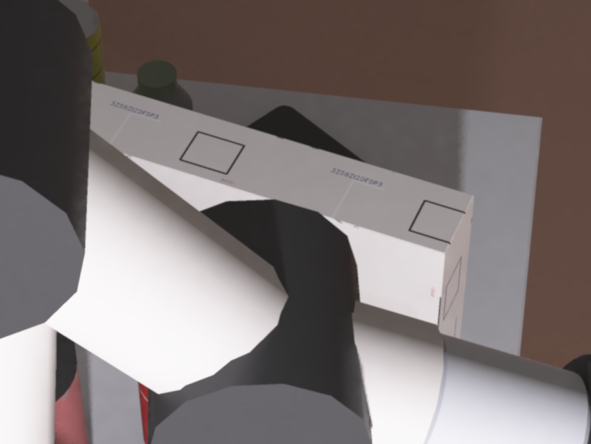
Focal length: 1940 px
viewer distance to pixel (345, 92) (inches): 107.9
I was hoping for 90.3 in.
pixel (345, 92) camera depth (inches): 107.9
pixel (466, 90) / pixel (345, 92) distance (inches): 6.7
